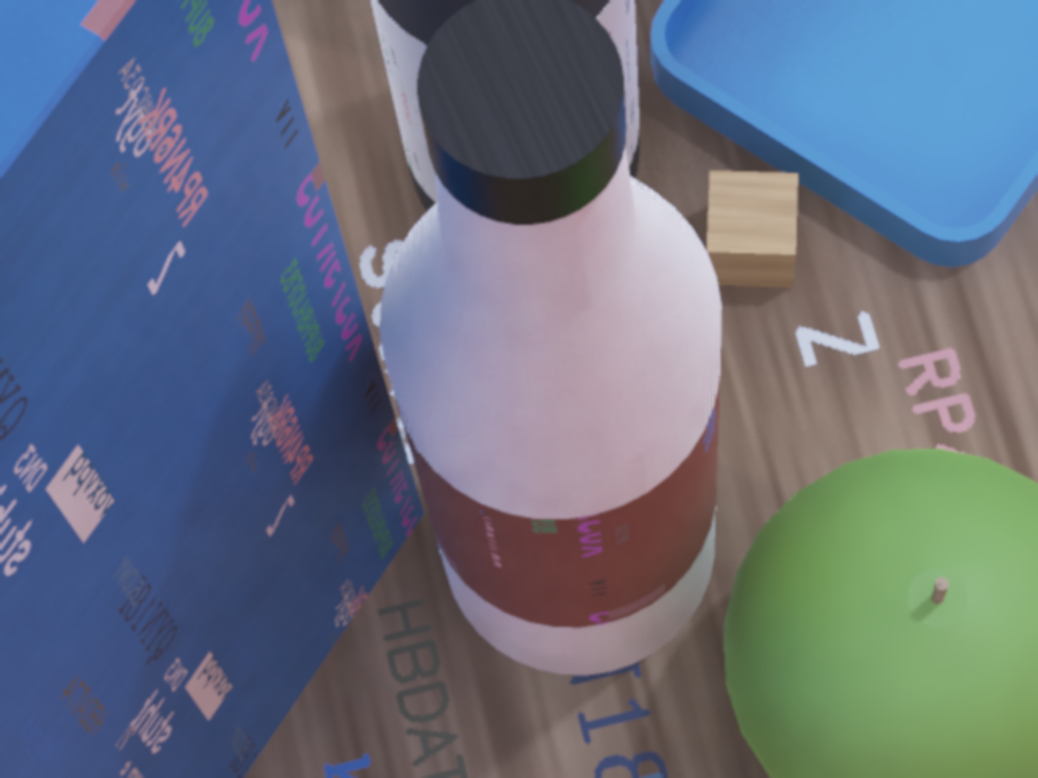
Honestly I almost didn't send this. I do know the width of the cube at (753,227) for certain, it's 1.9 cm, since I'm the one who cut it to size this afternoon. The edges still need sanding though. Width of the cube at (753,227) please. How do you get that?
Actual size = 1.9 cm, as given
Answer: 1.9 cm
